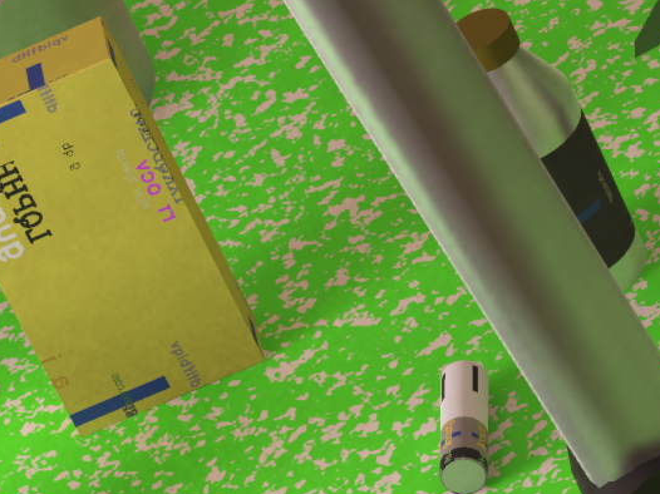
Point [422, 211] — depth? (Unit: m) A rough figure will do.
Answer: Roughly 2.2 metres.
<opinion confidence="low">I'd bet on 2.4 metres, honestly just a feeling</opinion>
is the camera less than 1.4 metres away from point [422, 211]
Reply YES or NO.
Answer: NO.
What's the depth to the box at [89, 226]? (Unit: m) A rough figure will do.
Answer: Roughly 2.7 metres.
